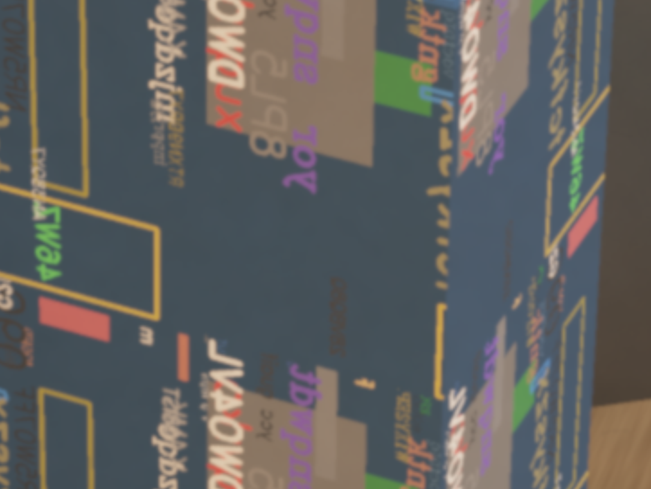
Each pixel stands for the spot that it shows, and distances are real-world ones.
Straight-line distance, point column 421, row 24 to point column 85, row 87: 2.2in.
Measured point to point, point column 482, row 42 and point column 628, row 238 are 10.3in apart.
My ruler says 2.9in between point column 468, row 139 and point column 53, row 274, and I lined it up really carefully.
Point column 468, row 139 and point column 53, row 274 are 2.9in apart.
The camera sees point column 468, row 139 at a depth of 27.3in.
